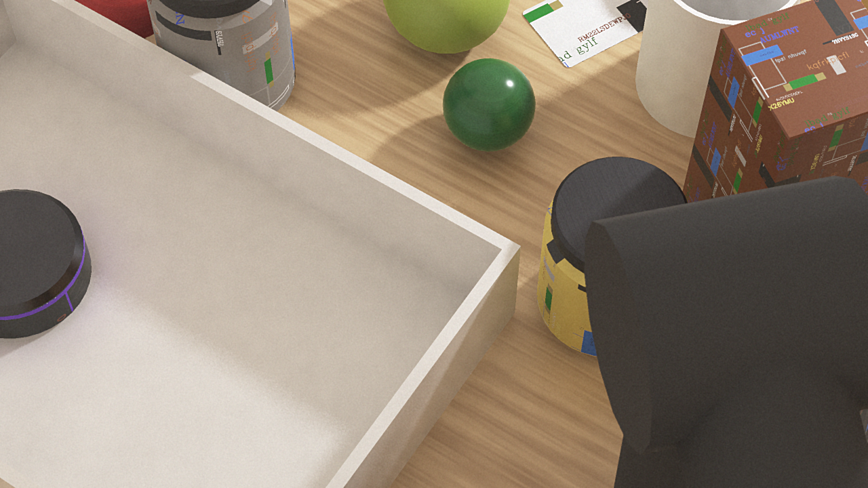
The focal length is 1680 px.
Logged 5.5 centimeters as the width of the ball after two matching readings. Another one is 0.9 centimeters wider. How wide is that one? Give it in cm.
It works out to 6.4 centimeters.

